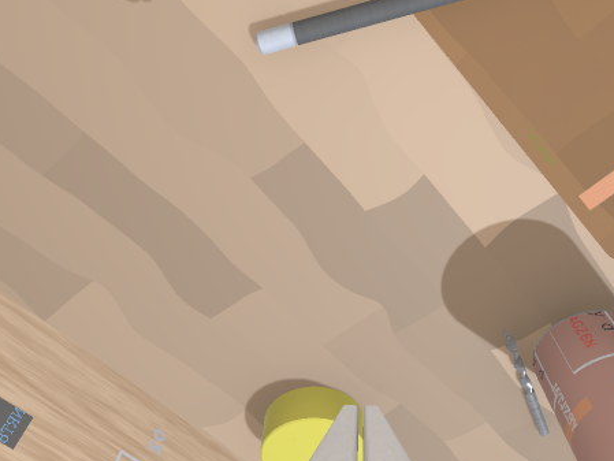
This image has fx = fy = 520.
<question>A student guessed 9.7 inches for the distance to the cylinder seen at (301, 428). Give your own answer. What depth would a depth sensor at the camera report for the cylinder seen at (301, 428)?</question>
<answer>9.9 inches</answer>
